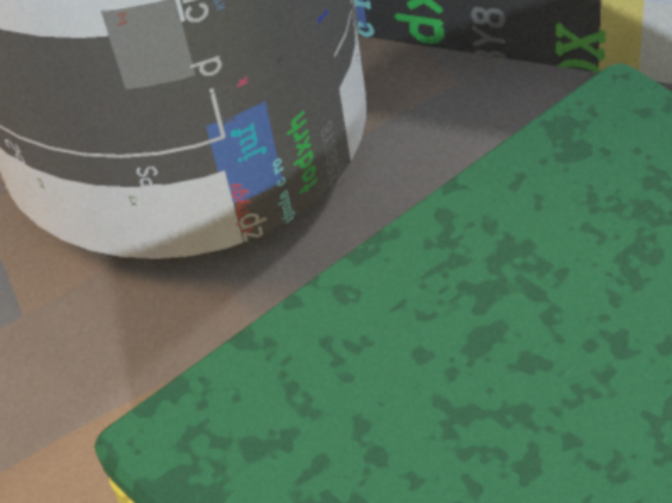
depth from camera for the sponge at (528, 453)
Approximately 0.167 metres.
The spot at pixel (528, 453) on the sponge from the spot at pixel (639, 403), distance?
Approximately 0.015 metres.
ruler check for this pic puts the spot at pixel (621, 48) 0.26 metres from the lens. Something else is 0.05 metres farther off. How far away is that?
0.31 metres.
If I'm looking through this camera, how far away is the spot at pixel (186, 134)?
Approximately 0.22 metres.
